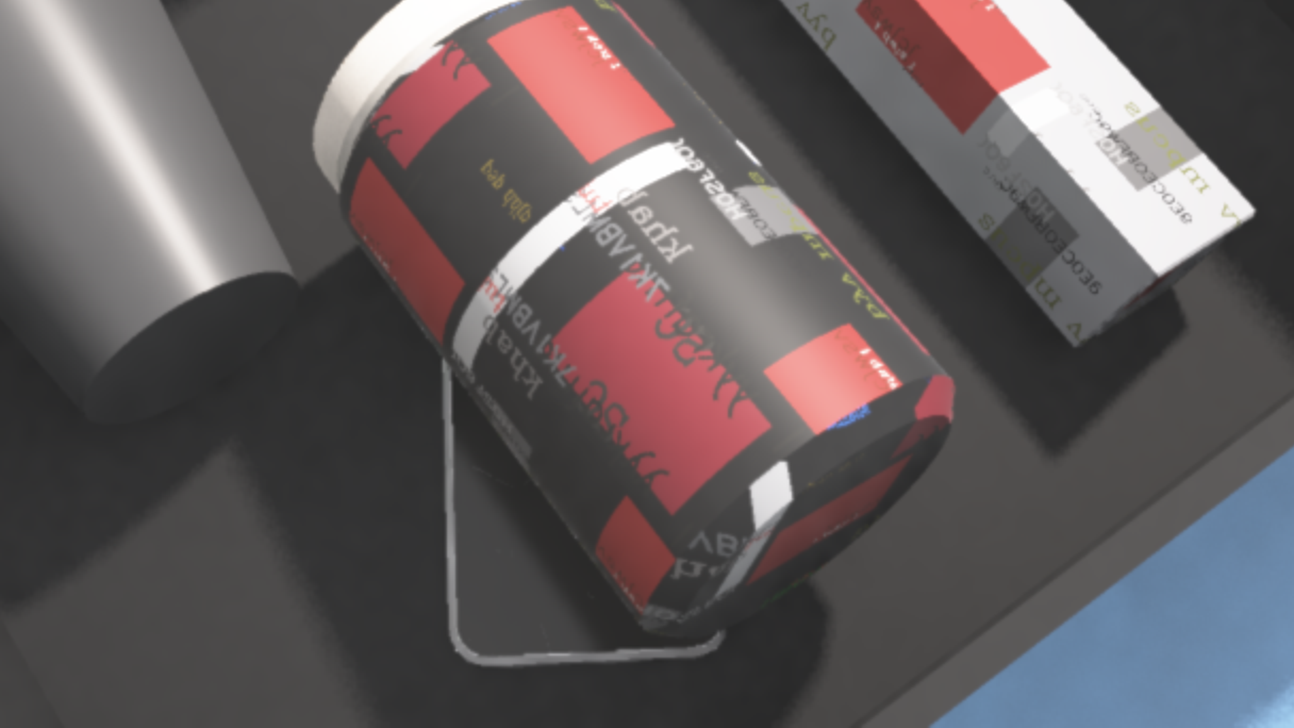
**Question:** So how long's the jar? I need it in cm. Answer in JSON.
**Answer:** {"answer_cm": 16.4}

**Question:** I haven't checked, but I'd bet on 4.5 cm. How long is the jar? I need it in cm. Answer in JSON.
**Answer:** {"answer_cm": 16.4}

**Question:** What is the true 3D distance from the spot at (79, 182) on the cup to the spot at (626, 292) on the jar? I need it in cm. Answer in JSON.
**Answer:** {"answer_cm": 13.3}

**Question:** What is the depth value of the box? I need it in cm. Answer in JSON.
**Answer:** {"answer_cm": 46.1}

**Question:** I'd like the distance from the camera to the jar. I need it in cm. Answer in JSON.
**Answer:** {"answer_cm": 37.9}

